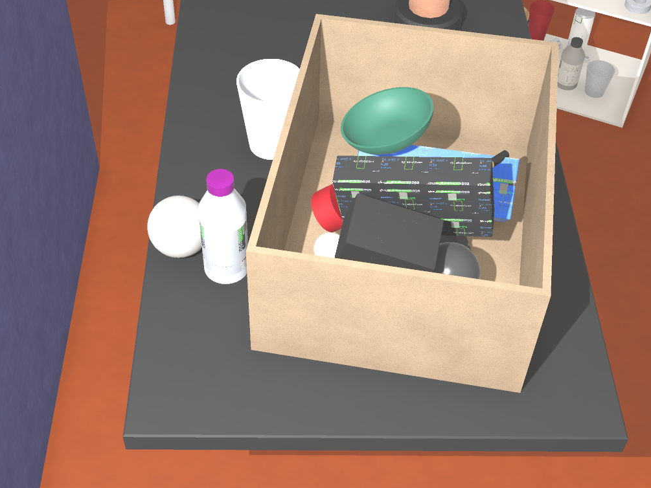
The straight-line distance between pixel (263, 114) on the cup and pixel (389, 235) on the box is 30 centimeters.
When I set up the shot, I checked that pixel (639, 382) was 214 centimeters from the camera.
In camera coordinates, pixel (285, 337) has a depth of 110 centimeters.
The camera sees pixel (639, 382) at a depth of 214 centimeters.
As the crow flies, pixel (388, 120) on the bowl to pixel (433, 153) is 7 centimeters.
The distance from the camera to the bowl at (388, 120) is 122 centimeters.
